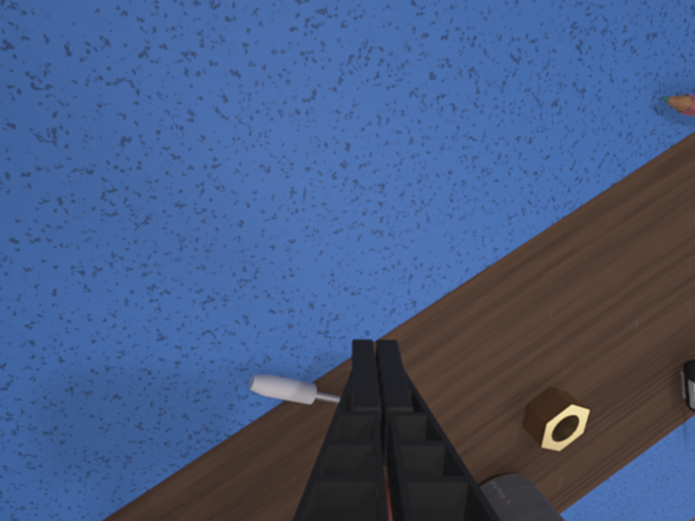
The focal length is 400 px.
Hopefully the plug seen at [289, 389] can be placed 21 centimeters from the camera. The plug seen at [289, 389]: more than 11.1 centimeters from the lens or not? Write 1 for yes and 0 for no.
1
